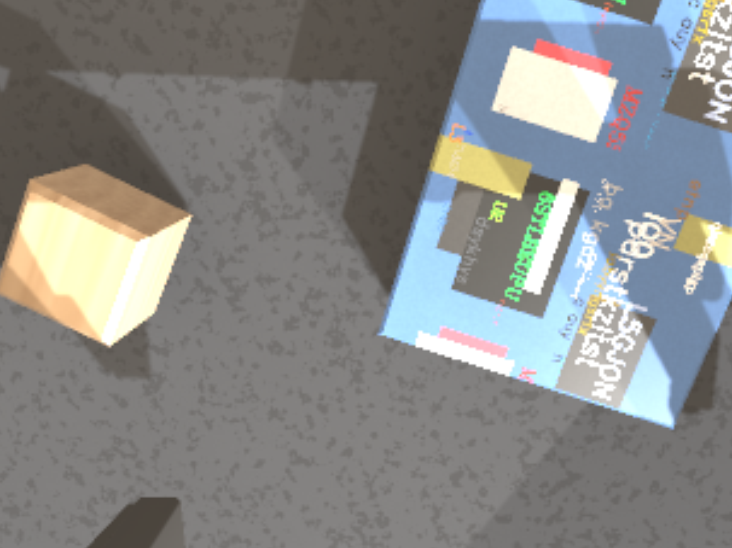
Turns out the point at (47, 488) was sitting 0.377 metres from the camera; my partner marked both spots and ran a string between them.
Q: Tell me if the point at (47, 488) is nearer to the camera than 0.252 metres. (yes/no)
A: no
